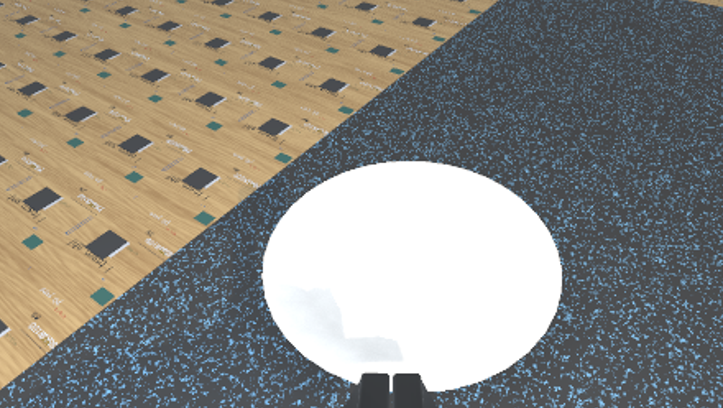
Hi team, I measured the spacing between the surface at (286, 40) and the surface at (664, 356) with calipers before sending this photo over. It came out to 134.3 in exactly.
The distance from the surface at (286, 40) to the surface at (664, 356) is 134.3 in.
